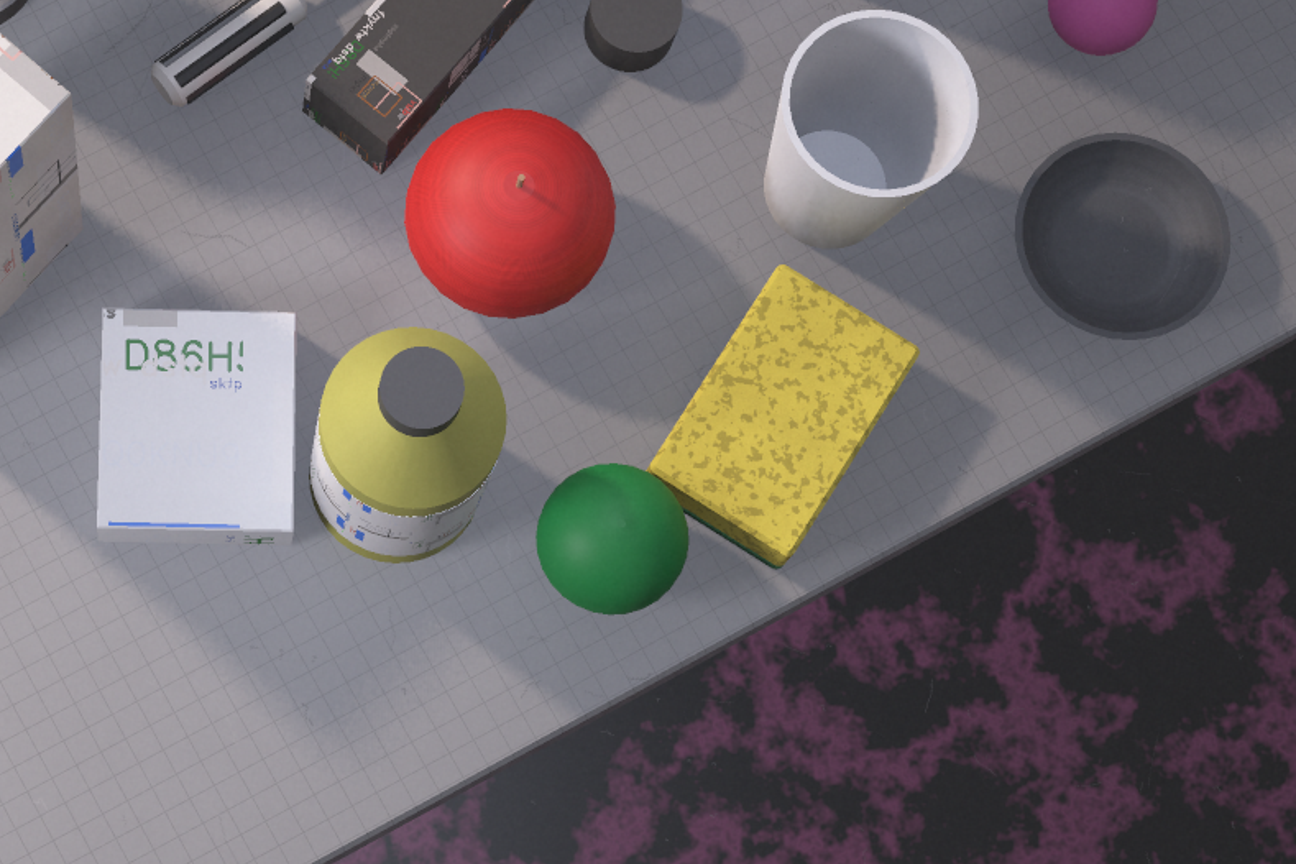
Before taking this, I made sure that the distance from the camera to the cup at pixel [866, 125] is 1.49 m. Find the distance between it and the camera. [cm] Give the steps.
Depth = 149.0 cm (given)
There's nothing to calculate: the depth is 149.0 cm.
